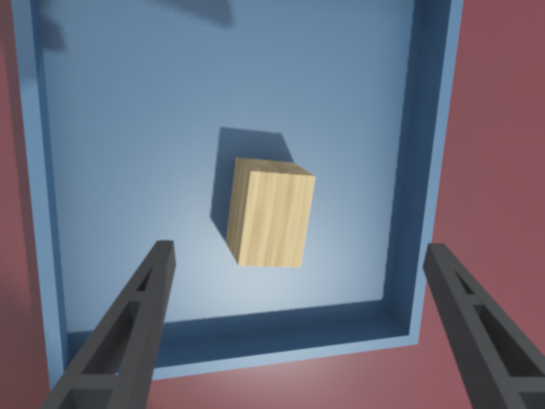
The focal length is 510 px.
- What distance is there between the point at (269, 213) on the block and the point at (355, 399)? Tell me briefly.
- Close to 147 mm.
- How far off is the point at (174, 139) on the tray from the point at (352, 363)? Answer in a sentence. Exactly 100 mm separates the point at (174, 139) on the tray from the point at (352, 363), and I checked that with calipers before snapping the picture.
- I get 100 mm.
